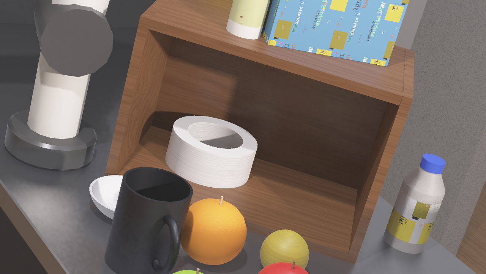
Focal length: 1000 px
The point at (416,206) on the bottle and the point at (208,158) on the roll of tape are 27 centimetres apart.
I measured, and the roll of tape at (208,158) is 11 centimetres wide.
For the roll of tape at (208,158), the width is 11 centimetres.
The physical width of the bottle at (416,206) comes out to 5 centimetres.
